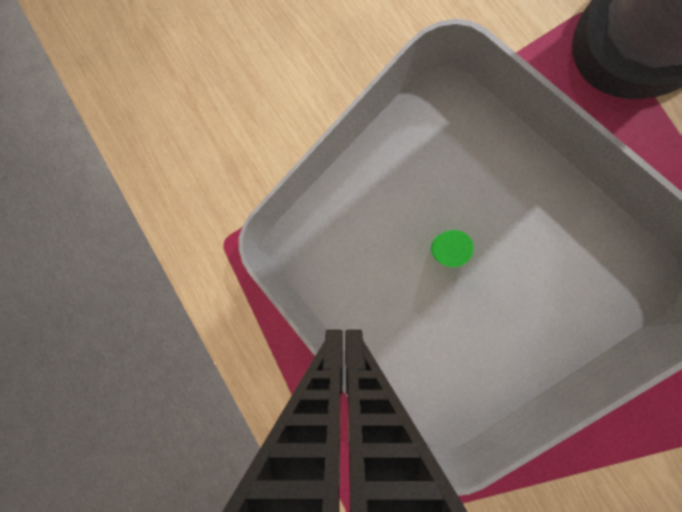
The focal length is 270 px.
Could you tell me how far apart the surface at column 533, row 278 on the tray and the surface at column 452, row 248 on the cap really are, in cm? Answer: 7.4 centimeters
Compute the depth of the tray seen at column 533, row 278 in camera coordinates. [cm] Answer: 20.9 centimeters
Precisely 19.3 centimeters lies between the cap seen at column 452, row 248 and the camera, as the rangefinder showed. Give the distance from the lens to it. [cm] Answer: 19.3 centimeters
